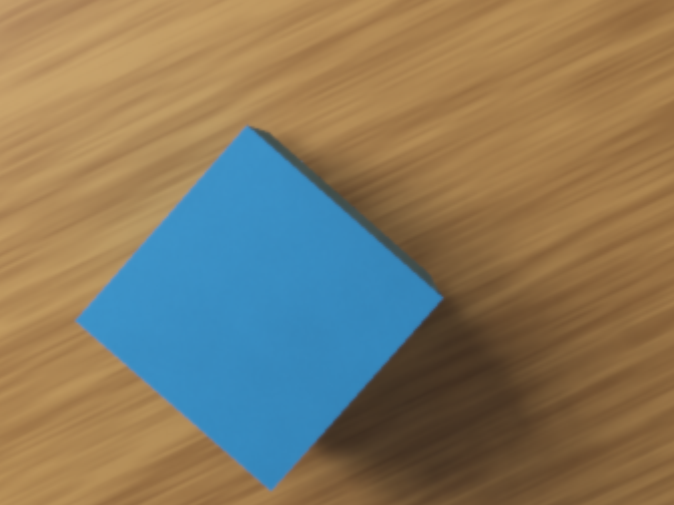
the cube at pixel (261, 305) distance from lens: 9 inches
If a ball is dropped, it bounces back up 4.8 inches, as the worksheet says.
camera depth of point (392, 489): 11 inches
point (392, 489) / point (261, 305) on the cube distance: 2.9 inches
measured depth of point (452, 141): 10.8 inches
